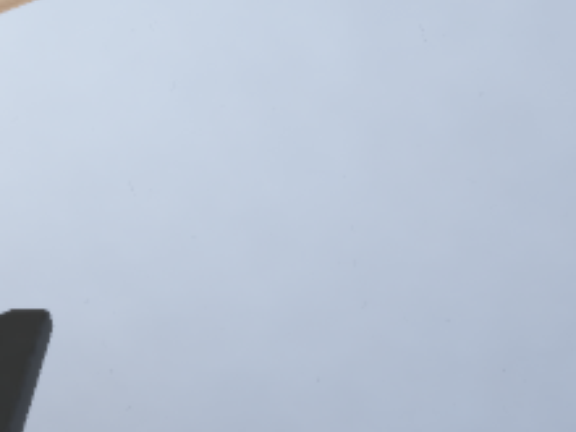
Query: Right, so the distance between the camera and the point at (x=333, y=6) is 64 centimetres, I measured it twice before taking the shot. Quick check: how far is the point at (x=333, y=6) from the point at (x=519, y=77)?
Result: I get 13.8 centimetres.
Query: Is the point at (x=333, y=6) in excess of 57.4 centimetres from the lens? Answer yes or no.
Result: Yes
